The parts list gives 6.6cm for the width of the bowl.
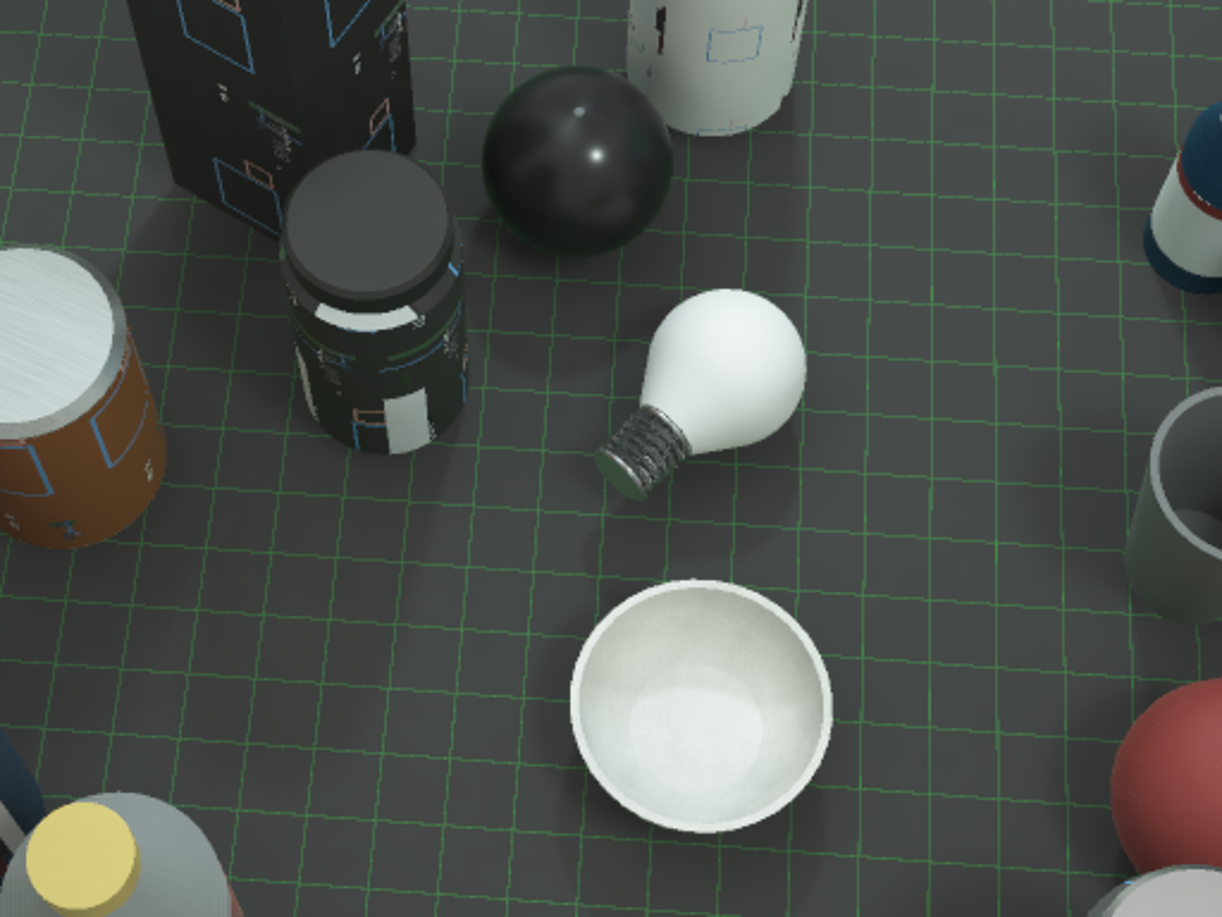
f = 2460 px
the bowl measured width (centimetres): 6.6
